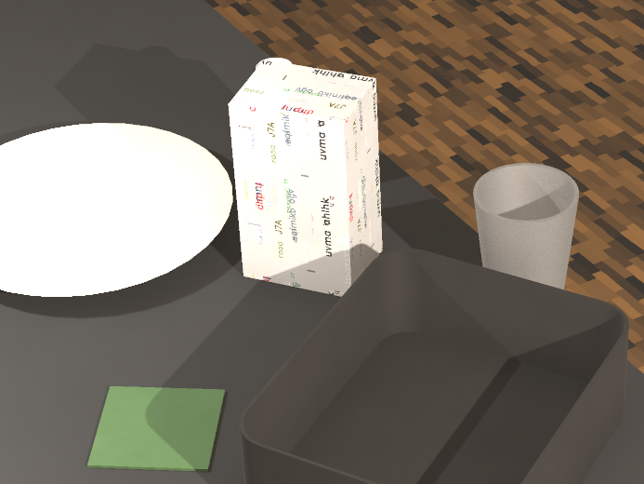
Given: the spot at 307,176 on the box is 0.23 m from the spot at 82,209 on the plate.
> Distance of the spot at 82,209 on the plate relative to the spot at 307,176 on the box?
I get 0.23 m.
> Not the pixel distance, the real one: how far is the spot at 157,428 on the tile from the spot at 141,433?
0.01 m
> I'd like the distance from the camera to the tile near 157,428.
The depth is 1.32 m.
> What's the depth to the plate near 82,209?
The depth is 1.53 m.
